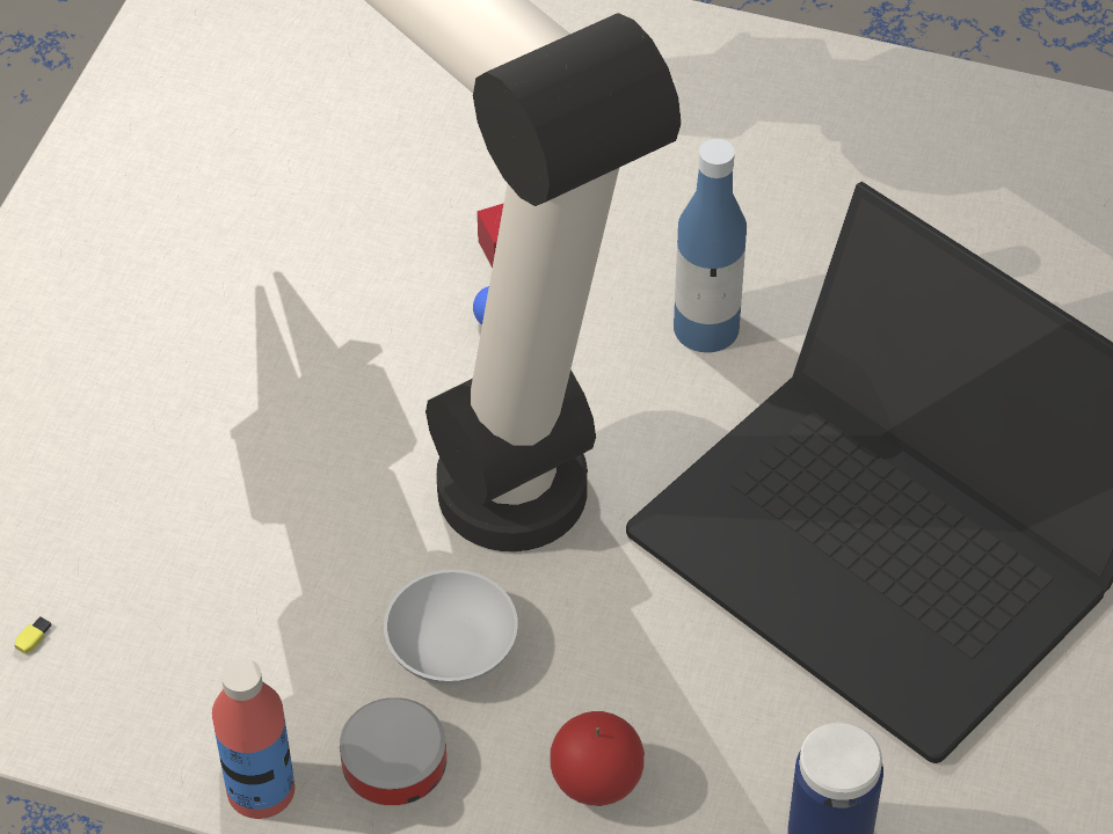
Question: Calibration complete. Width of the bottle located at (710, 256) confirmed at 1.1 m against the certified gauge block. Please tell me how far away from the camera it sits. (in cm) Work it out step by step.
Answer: 1.1 m can't be right, so I'll go by the picture.
Physical size ≈ 5.8 cm
Endpoints: (677, 243), (744, 247)
Size in pixels = √((744 − 677)² + (247 − 243)²) = 67 px
Focal length ≈ 2760 px
Distance = focal length × physical size / size in pixels = 2760 × 5.8 / 67 = 238.9 cm
